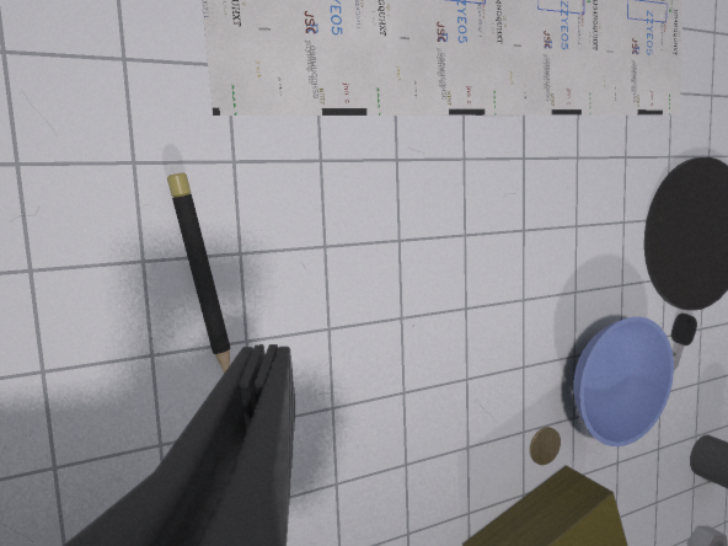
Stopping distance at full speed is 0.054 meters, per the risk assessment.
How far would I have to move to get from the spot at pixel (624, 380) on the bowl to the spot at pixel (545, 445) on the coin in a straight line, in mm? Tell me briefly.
Around 71 mm, point to point.
